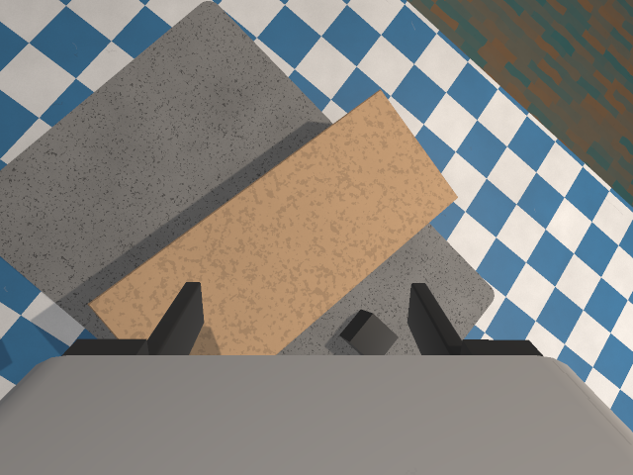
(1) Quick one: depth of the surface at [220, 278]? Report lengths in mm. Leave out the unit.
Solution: 219
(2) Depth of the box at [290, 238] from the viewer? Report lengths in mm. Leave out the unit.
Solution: 229
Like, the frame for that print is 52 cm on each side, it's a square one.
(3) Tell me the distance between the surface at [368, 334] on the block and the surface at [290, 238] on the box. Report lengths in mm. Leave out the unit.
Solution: 99
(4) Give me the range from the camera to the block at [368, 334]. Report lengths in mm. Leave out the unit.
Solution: 280
